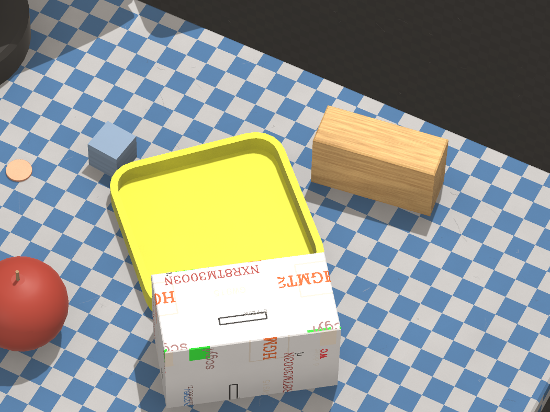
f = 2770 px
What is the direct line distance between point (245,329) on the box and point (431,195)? 0.21 m.
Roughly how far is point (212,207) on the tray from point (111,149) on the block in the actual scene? 0.09 m.
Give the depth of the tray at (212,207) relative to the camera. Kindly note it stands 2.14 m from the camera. 2.14 m.
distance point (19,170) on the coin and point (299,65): 0.57 m.
